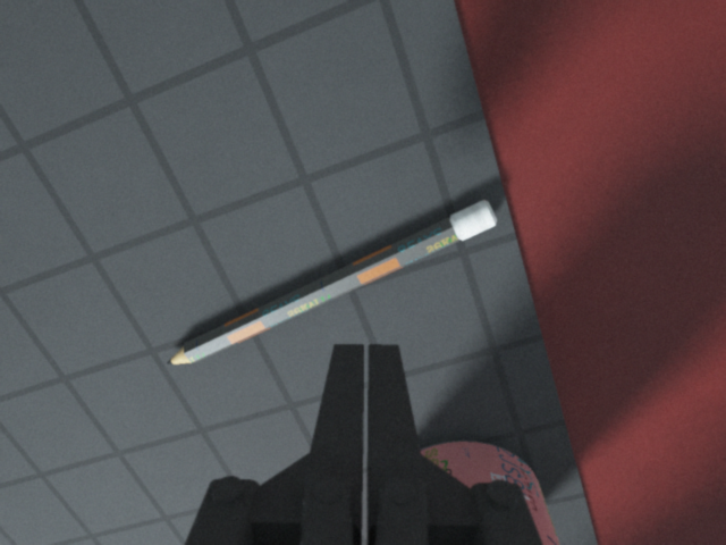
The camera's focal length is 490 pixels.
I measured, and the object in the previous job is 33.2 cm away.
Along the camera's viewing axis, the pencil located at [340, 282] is 16.4 cm out.
